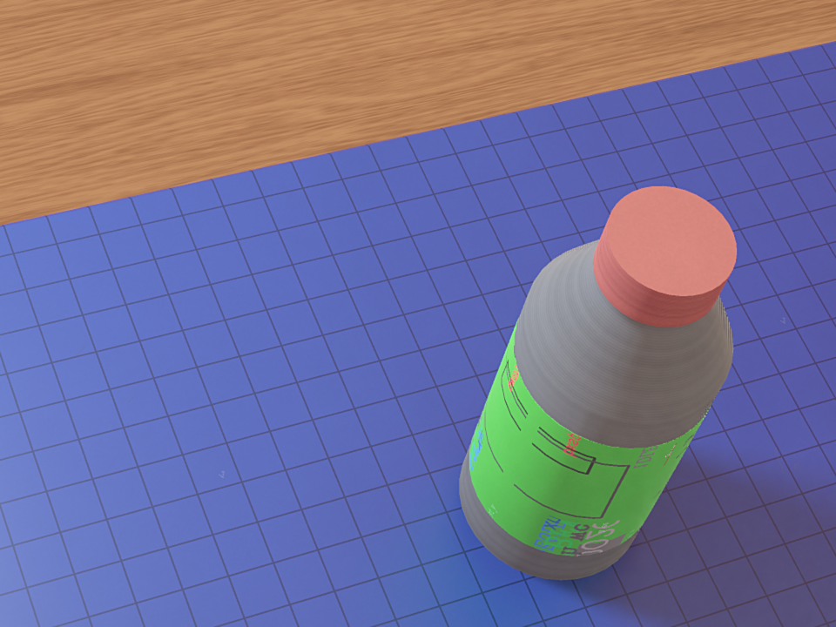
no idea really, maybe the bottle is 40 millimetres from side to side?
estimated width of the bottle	50 millimetres
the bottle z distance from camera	455 millimetres
